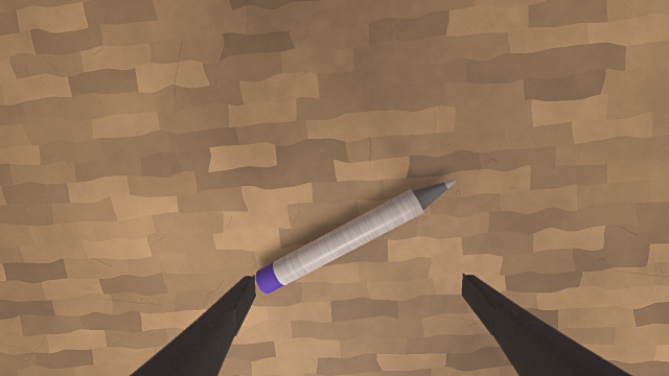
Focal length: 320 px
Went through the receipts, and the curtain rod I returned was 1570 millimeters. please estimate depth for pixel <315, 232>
220 millimeters
